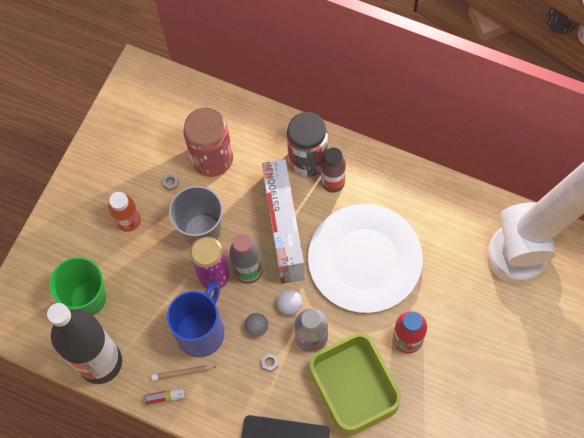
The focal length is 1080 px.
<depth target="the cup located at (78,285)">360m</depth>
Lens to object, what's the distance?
Roughly 1.85m. The 360m figure must have the wrong number or unit.
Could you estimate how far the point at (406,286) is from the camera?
1.82m.
